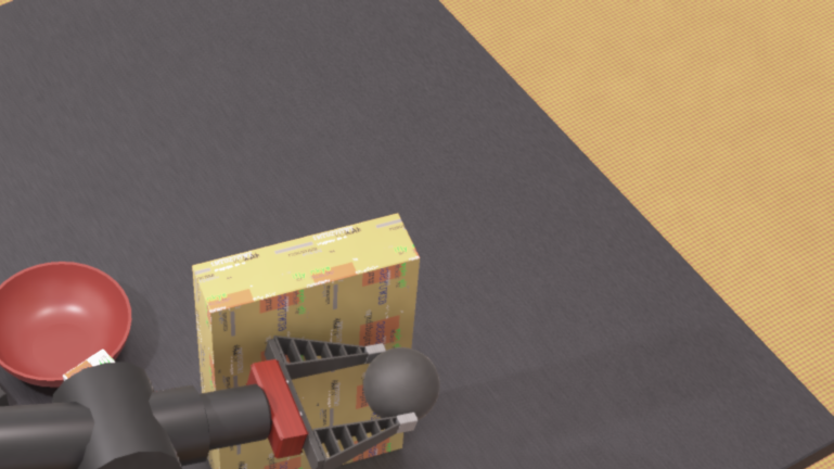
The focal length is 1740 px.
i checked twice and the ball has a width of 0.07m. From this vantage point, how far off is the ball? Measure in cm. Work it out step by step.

Physical span ≈ 7.0 cm, as given
Endpoints: (363, 380), (439, 385)
Span in pixels = √((439 - 363)² + (385 - 380)²) = 76 px
Depth = focal length × physical span / span in pixels = 1740 × 7.0 / 76 = 160.3 cm
